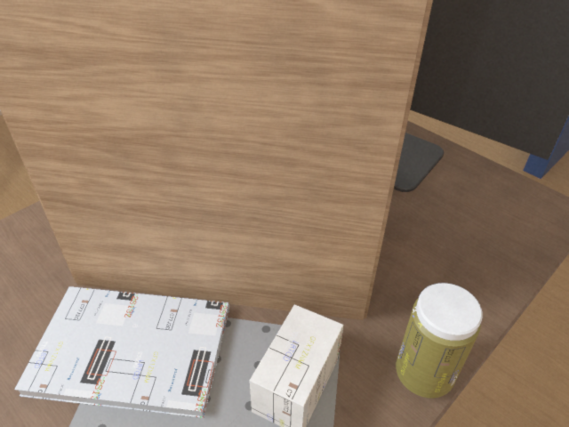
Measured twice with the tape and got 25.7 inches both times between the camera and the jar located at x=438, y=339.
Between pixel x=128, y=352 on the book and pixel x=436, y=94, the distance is 29.3 inches.
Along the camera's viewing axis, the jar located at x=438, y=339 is 25.7 inches out.
